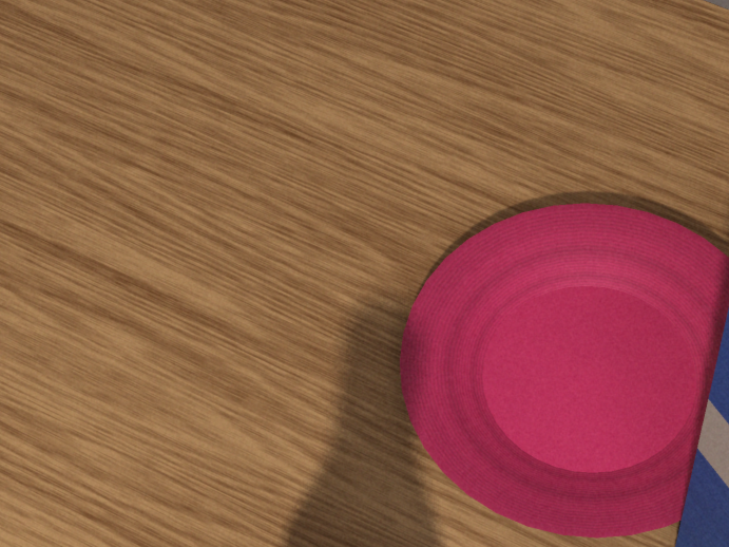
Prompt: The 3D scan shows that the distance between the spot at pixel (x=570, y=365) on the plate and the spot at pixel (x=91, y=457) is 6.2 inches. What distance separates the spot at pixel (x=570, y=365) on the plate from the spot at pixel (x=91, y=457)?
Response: 6.2 inches

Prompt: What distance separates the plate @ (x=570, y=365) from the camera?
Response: 23.4 inches

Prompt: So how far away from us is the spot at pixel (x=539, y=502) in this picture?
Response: 22.1 inches

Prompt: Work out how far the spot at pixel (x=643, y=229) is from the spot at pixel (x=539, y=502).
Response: 4.2 inches

